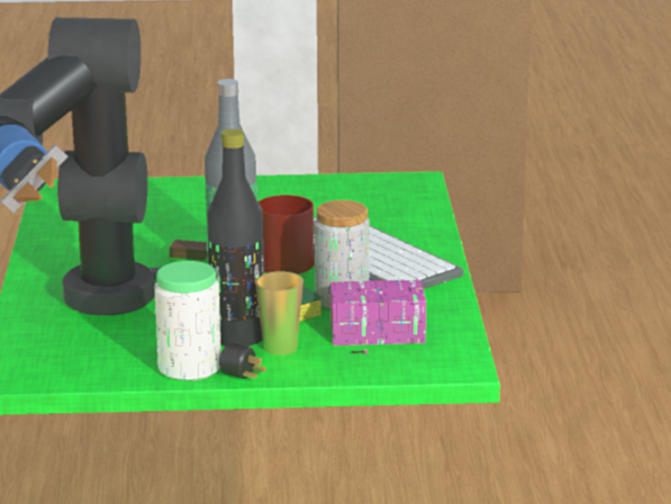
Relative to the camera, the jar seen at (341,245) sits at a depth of 2.75 m.
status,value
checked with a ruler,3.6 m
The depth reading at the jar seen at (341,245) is 3.6 m.
